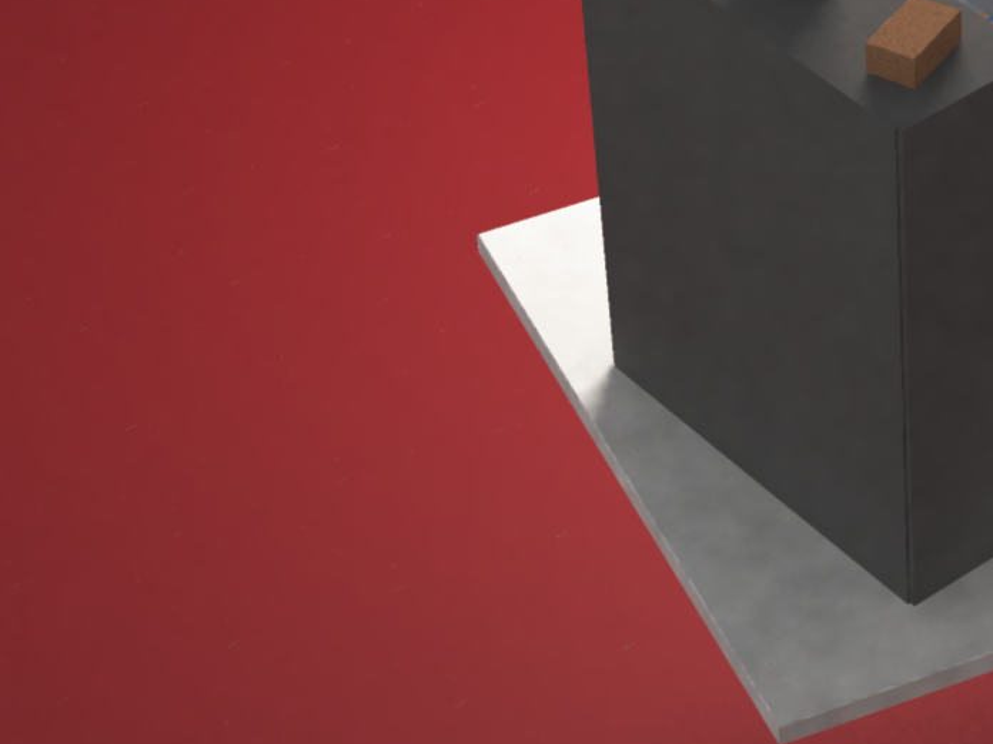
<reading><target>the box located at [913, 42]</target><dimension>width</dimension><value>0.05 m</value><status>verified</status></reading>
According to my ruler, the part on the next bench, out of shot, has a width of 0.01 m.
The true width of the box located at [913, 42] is 0.05 m.
